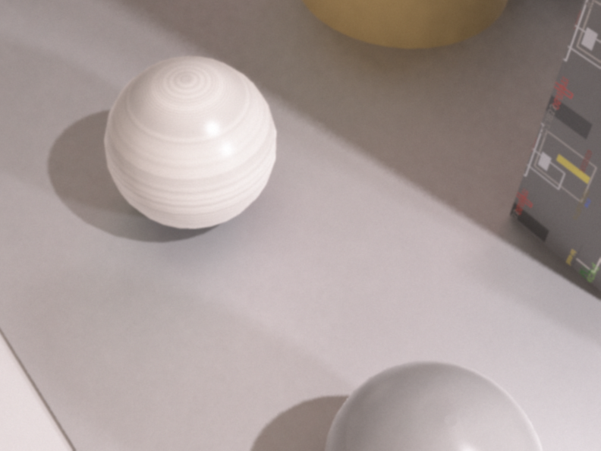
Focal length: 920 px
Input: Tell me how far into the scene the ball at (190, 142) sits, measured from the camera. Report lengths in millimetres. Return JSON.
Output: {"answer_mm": 276}
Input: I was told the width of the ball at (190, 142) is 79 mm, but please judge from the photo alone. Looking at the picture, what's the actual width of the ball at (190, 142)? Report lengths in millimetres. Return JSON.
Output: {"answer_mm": 54}
